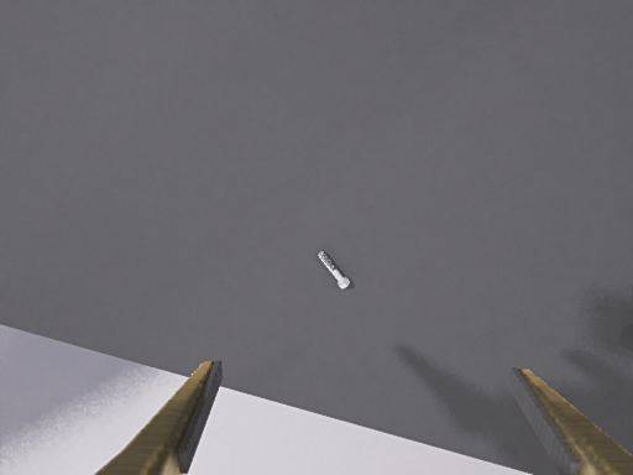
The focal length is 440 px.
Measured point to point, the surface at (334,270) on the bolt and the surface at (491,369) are 9.7 centimetres apart.
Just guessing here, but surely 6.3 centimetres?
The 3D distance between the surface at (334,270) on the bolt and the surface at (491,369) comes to 9.7 centimetres.
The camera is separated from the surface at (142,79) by 15.9 centimetres.
